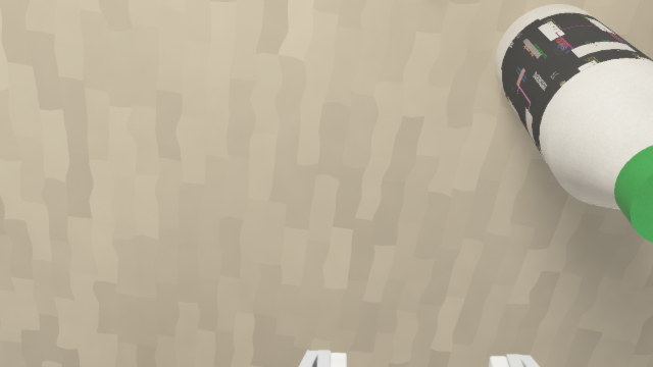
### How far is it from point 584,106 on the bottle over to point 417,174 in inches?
5.5 inches

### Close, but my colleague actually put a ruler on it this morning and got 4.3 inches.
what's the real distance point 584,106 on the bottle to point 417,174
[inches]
4.3 inches

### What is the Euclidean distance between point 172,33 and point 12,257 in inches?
5.6 inches

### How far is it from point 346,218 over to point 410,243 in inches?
1.3 inches

